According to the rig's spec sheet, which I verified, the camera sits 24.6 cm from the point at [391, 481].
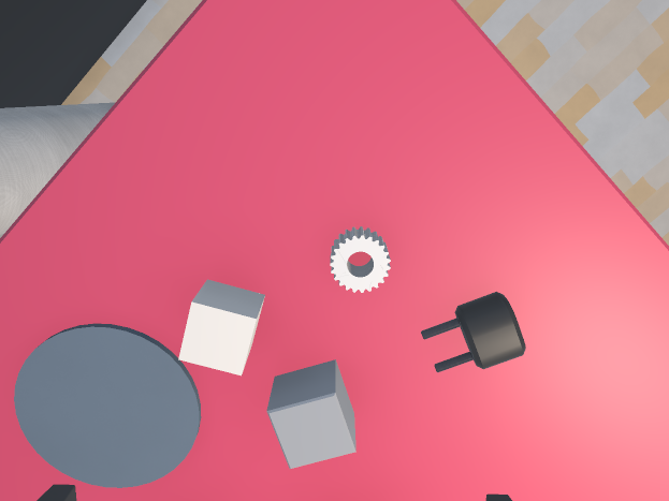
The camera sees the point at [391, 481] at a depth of 24.6 cm.
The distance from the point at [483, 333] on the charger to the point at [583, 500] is 11.3 cm.
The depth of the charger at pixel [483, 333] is 20.2 cm.
